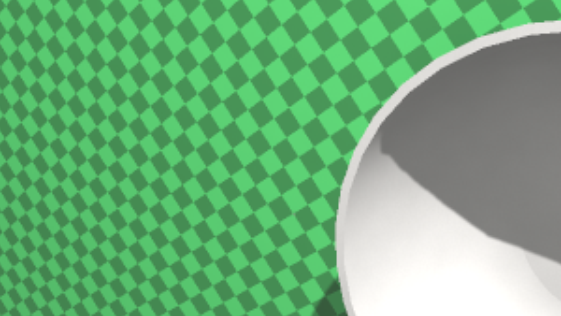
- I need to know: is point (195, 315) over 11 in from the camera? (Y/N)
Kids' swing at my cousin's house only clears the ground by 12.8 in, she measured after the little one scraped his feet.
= Y
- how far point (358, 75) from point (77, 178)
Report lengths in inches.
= 6.8
